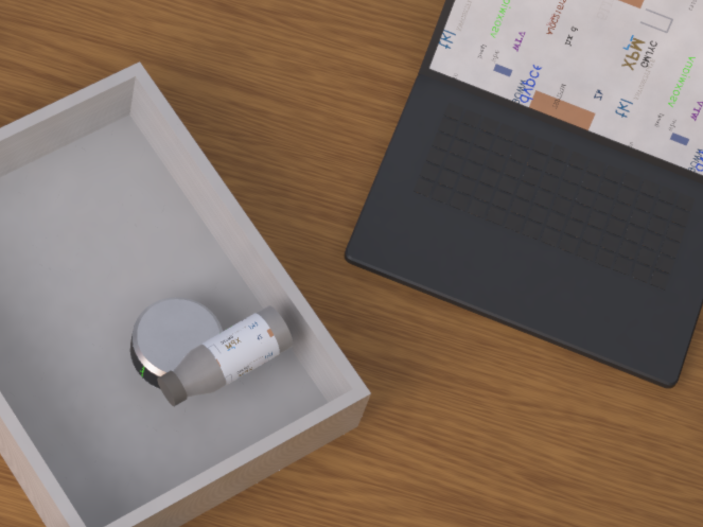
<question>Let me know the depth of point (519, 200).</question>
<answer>~2.37 m.</answer>
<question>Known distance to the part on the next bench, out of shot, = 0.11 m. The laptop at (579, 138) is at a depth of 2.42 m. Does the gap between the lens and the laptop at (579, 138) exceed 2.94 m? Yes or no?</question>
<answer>No.</answer>
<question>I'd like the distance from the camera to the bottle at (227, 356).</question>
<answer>~2.17 m.</answer>
